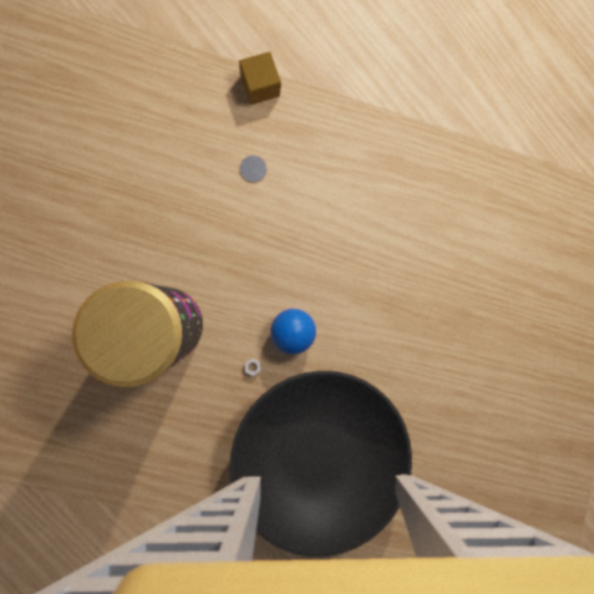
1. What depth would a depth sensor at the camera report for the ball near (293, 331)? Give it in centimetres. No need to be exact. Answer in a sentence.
The ball near (293, 331) is at a depth of 38 cm.
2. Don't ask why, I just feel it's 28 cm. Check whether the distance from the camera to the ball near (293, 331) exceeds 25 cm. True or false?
True
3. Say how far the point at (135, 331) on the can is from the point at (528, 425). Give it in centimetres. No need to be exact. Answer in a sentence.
As the crow flies, the point at (135, 331) on the can to the point at (528, 425) is 37 cm.
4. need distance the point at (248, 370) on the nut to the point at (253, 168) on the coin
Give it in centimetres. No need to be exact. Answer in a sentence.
The distance from the point at (248, 370) on the nut to the point at (253, 168) on the coin is 18 cm.
